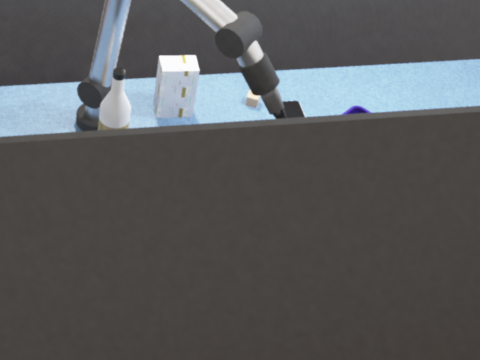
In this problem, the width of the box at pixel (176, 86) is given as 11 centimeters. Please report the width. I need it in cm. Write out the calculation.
Physical size ≈ 11.0 cm, as given
There's nothing to calculate: the width is 11.0 cm.
